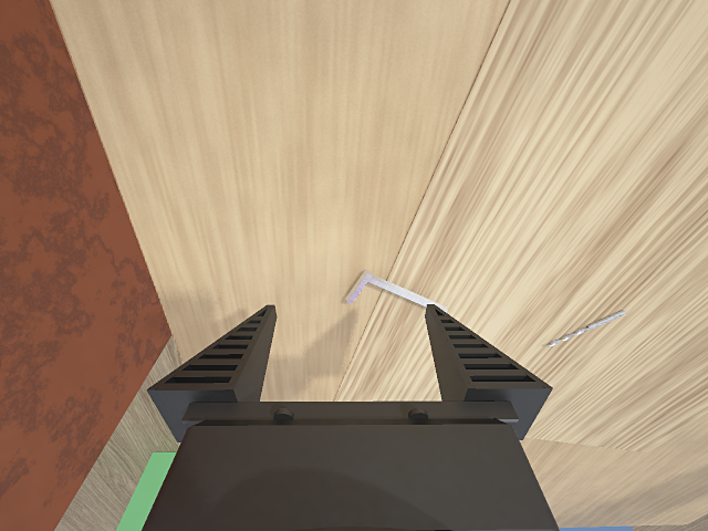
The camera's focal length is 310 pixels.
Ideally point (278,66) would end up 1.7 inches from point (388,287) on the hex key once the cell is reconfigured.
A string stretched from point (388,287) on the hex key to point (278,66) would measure 4.4 inches.
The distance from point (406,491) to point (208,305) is 6 inches.
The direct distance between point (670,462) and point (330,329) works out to 16.2 inches.
